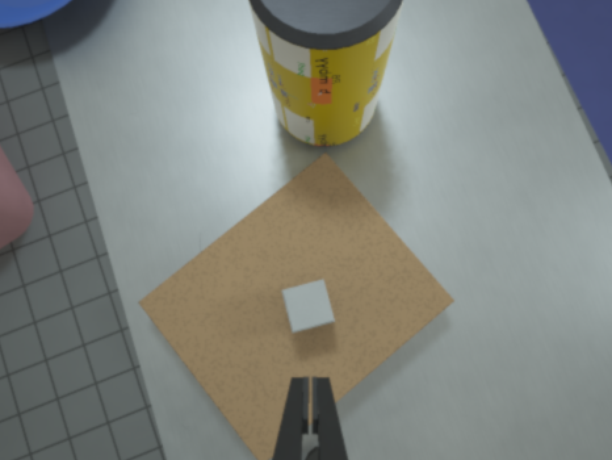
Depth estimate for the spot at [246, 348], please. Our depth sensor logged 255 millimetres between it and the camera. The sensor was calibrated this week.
255 millimetres

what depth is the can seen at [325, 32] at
191 millimetres

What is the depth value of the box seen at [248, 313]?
260 millimetres

